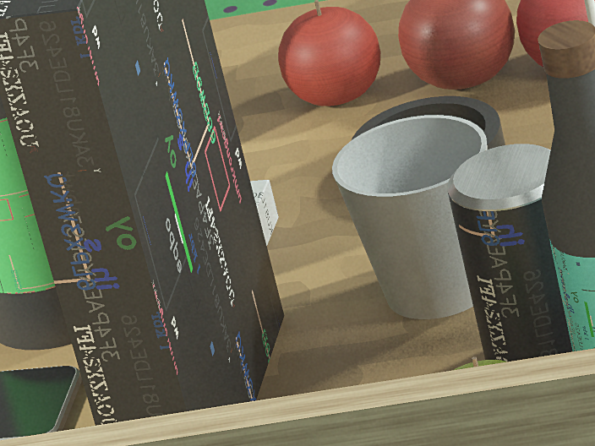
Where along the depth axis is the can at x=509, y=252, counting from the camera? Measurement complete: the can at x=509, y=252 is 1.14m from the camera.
1.14m
